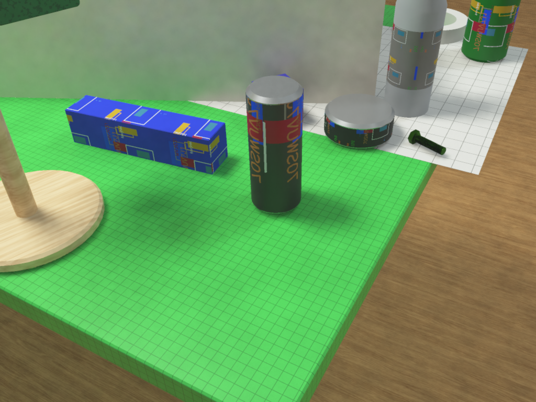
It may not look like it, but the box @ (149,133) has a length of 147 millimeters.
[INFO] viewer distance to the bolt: 463 millimeters
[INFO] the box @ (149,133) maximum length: 147 millimeters
